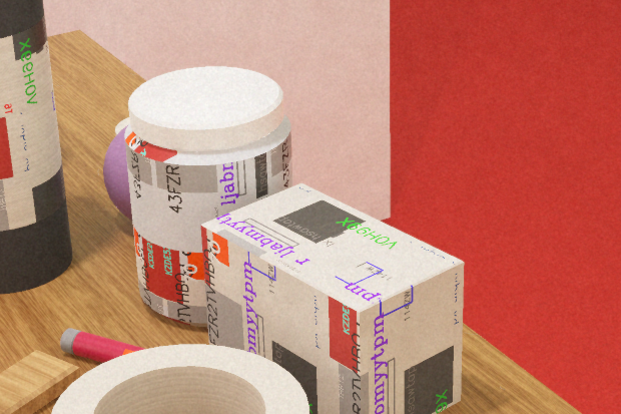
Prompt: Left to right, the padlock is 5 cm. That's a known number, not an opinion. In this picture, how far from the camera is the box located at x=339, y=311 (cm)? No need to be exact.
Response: 69

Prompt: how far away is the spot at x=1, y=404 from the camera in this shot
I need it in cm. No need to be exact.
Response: 74

